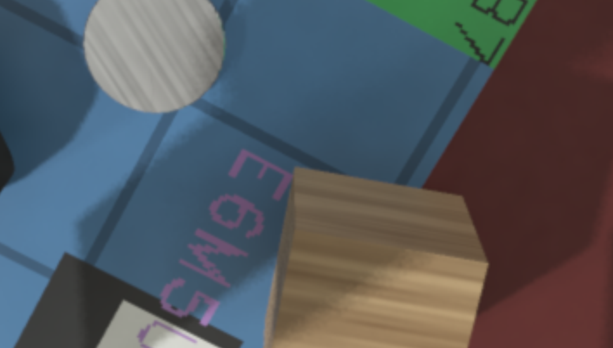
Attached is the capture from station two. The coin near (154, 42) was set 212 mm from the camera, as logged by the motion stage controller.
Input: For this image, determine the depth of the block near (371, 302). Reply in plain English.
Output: It's 197 mm away.
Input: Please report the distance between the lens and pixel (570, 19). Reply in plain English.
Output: Depth: 214 mm.
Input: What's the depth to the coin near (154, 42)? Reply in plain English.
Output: I'll go with the given 212 mm.
